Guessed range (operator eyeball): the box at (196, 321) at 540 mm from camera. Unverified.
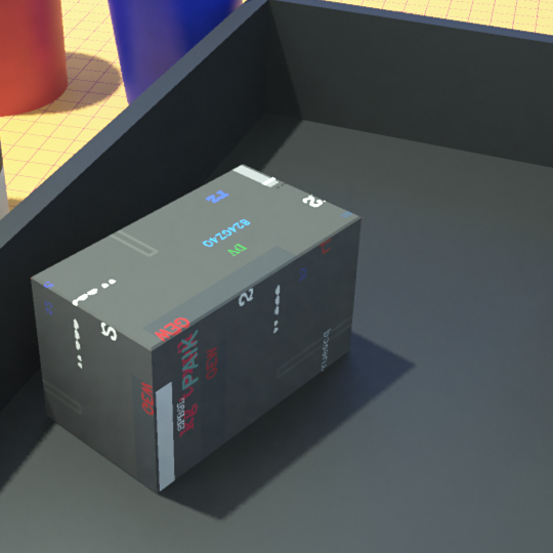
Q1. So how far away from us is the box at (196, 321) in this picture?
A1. 396 mm

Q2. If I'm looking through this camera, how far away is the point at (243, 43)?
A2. 624 mm

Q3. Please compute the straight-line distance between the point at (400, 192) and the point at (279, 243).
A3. 190 mm

